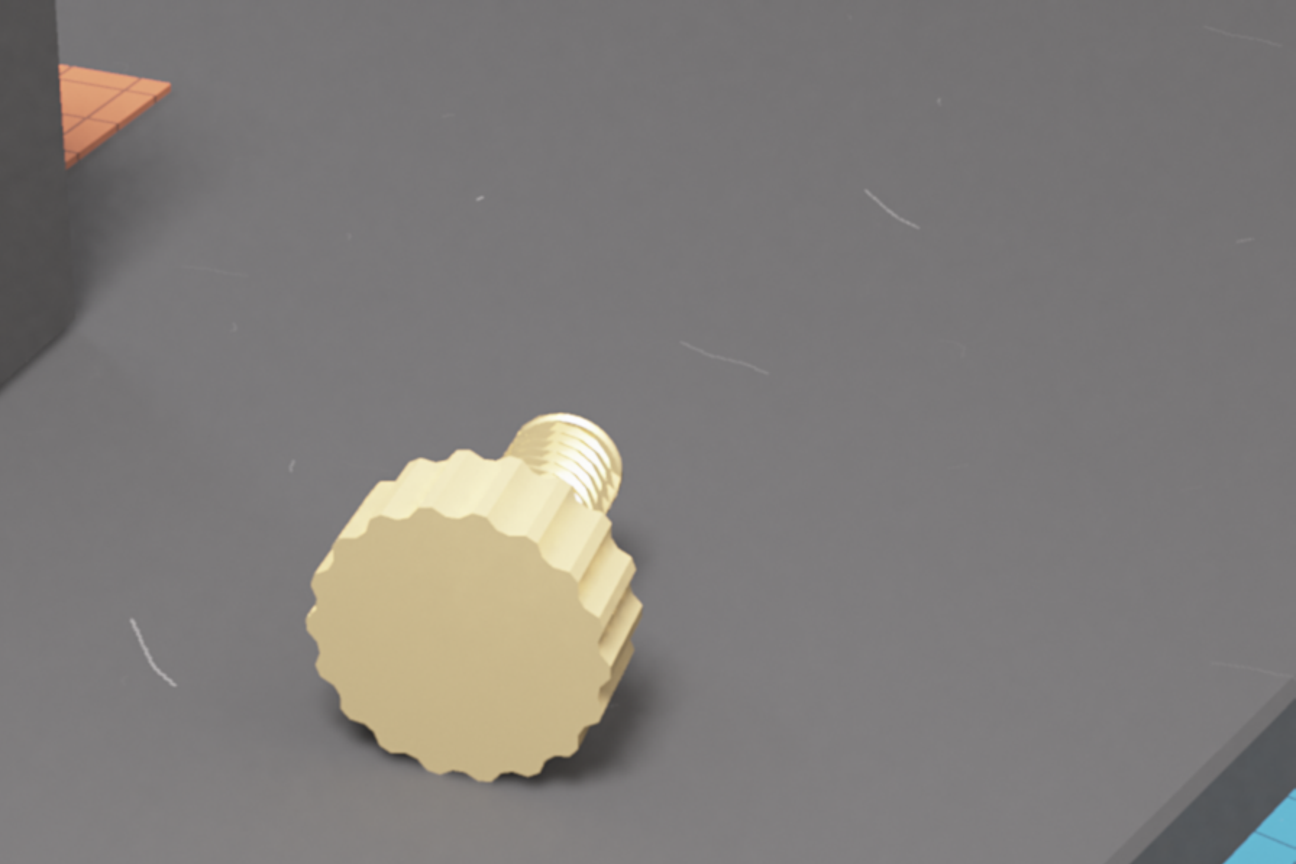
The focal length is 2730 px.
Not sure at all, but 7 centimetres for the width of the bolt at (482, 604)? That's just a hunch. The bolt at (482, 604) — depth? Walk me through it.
True size ~ 5.0 cm
Edge pixels: (307, 626), (628, 583)
Size in pixels = sqrt((628 - 307)**2 + (626 - 583)**2) = 324 px
Depth = focal length * true size / size in pixels = 2730 * 5.0 / 324 = 42.1 cm
